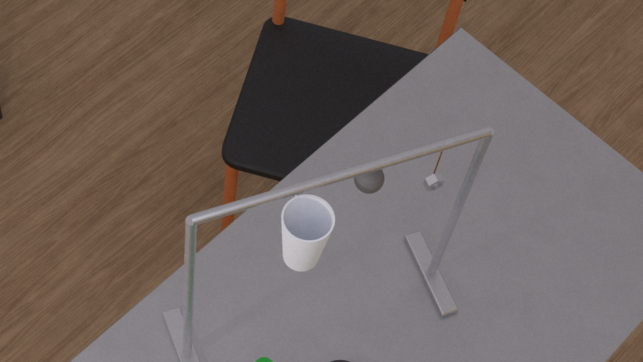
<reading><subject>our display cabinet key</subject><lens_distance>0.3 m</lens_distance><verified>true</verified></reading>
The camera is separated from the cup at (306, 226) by 1.8 m.
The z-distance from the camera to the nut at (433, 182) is 1.84 m.
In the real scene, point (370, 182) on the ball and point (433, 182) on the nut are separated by 0.13 m, point to point.
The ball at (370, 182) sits 1.75 m from the camera.
